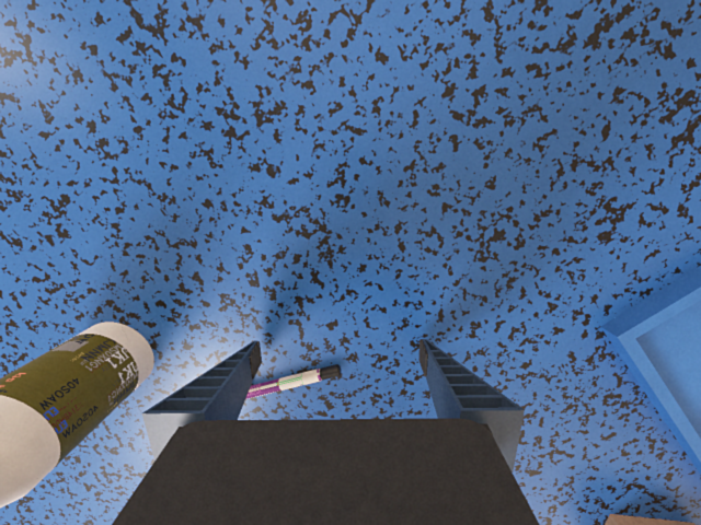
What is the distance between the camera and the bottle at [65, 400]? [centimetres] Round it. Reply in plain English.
Along the camera's viewing axis, the bottle at [65, 400] is 14 cm out.
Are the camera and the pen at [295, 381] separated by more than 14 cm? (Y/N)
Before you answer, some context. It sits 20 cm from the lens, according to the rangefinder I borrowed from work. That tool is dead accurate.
Y
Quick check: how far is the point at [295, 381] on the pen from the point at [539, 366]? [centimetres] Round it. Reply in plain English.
Taking depth into account, the point at [295, 381] on the pen and the point at [539, 366] are 17 cm apart.
